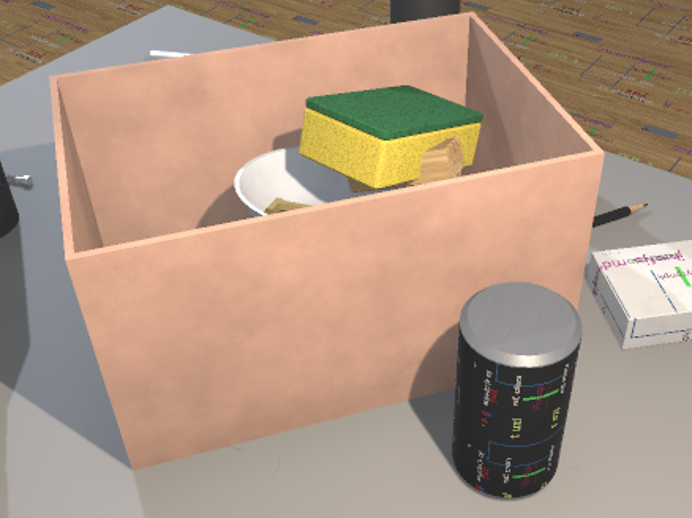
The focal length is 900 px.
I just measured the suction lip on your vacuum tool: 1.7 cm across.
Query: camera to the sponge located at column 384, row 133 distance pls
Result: The distance from the camera to the sponge located at column 384, row 133 is 54 cm.
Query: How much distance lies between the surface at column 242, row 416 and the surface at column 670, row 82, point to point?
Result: The direct distance between the surface at column 242, row 416 and the surface at column 670, row 82 works out to 213.2 cm.
